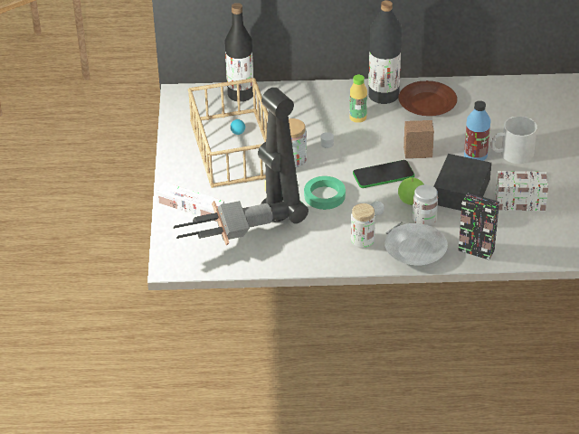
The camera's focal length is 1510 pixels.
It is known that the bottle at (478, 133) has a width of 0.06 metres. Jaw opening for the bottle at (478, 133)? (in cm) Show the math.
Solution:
True size = 6.0 cm (from the question)
There's nothing to calculate: the width is 6.0 cm.
